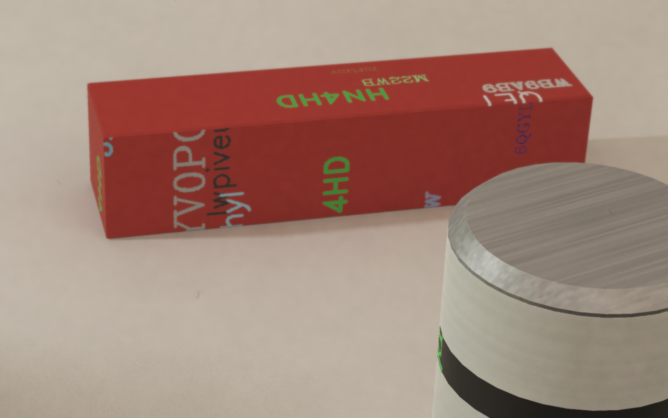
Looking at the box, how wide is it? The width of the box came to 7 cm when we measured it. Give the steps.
Actual span ≈ 7.0 cm (given)
So the width is 7.0 cm.
